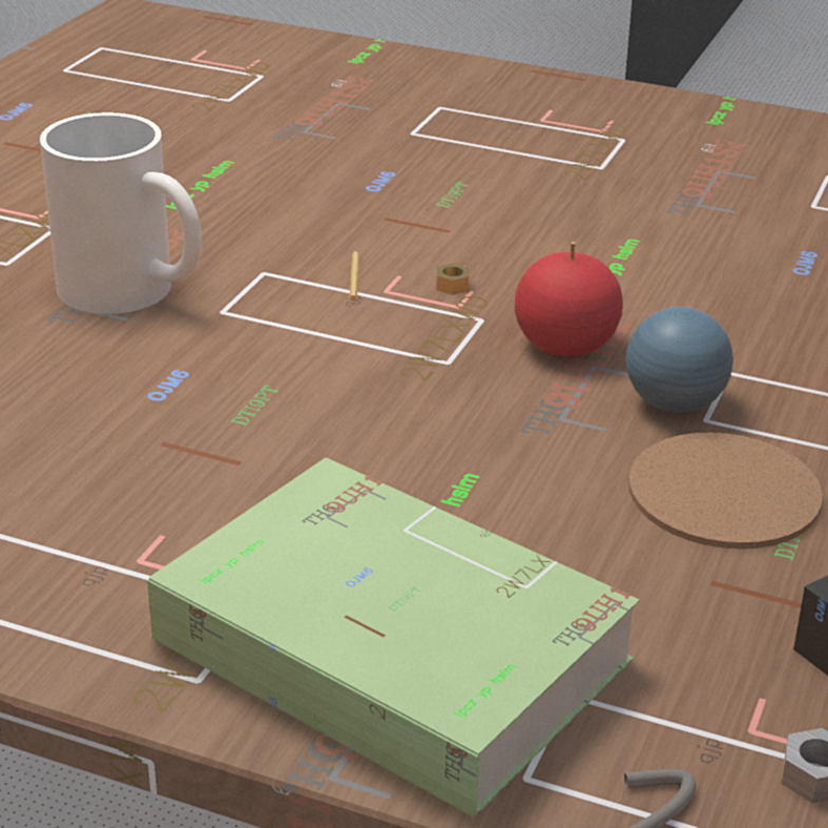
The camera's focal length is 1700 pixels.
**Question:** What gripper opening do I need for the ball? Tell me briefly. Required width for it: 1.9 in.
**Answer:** roughly 2.2 in

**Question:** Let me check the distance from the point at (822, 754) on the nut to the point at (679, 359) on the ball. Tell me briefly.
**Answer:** Around 10 in, point to point.

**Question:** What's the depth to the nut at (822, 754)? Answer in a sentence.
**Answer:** It's roughly 27.1 in from the lens.

